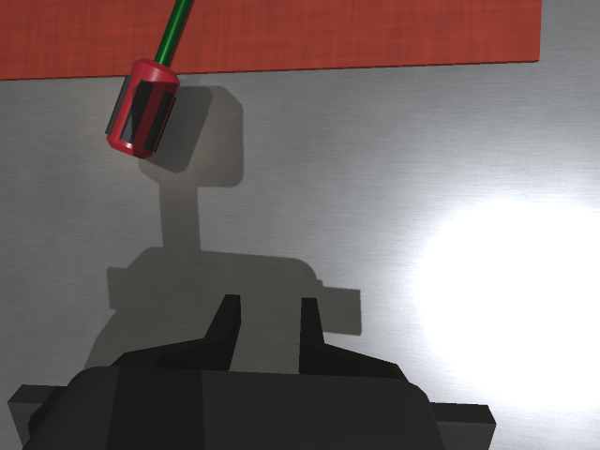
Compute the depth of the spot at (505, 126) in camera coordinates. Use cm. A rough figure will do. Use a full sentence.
The camera sees the spot at (505, 126) at a depth of 17 cm.
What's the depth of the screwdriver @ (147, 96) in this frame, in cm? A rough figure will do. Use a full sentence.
The camera sees the screwdriver @ (147, 96) at a depth of 18 cm.
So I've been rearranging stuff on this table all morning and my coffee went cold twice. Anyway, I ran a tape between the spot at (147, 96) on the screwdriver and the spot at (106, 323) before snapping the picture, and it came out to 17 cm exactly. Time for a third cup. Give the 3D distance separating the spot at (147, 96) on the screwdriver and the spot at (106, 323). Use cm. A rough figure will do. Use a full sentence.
Measured in 3D, the distance from the spot at (147, 96) on the screwdriver to the spot at (106, 323) is 17 cm.
